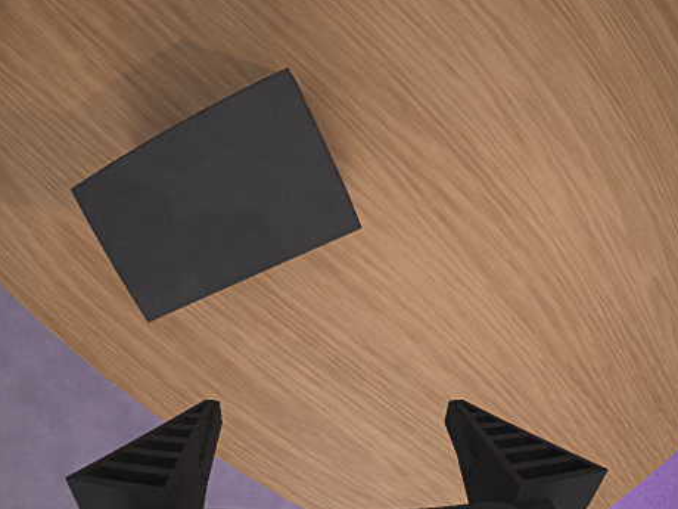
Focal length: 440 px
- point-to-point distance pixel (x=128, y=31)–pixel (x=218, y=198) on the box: 140 mm.
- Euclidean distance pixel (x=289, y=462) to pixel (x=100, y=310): 189 mm.
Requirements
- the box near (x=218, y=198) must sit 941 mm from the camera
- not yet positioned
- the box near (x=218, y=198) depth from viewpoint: 173 mm.
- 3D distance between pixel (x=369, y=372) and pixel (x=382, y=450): 81 mm.
